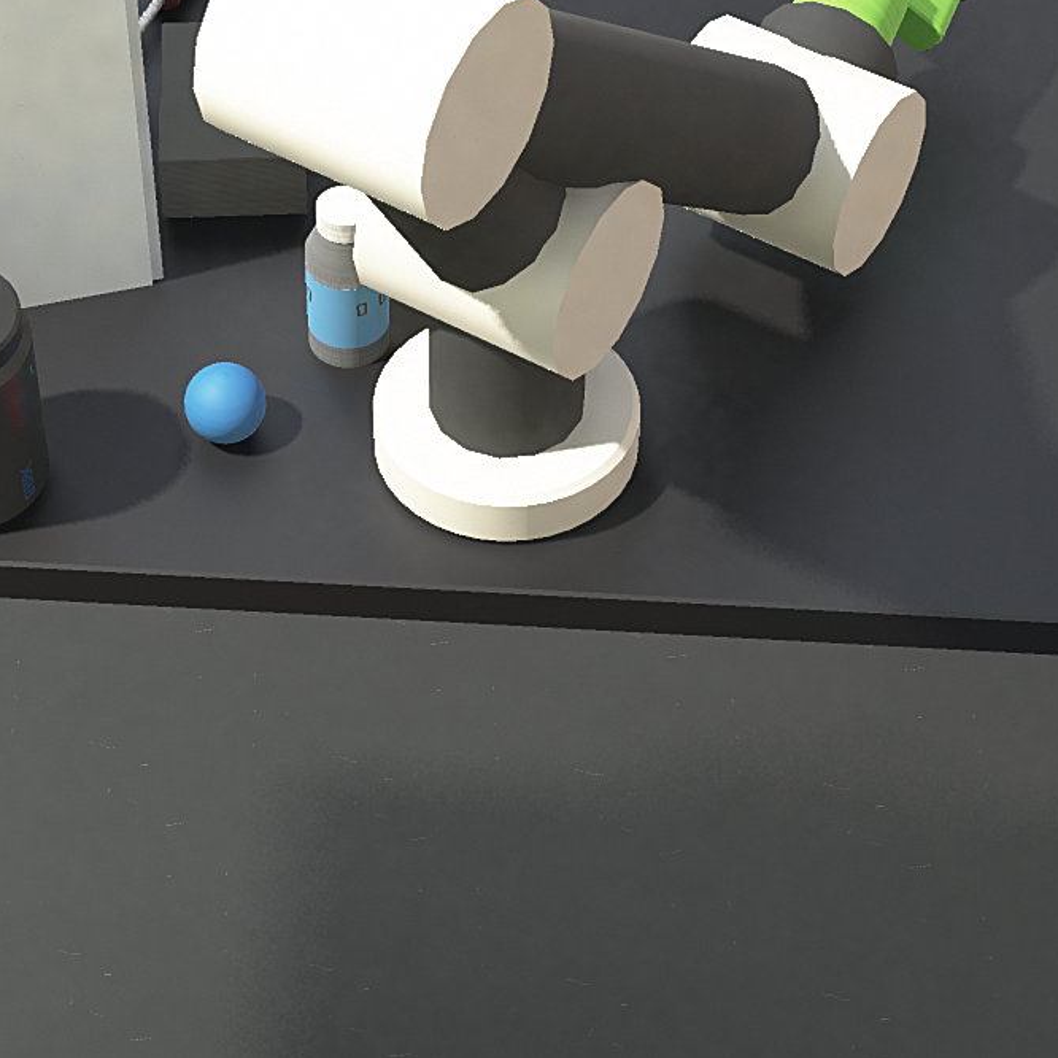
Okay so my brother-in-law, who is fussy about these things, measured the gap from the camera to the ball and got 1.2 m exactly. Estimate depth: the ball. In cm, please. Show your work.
Depth ≈ 120.0 cm (your figure)
There's nothing to calculate: the depth is 120.0 cm.
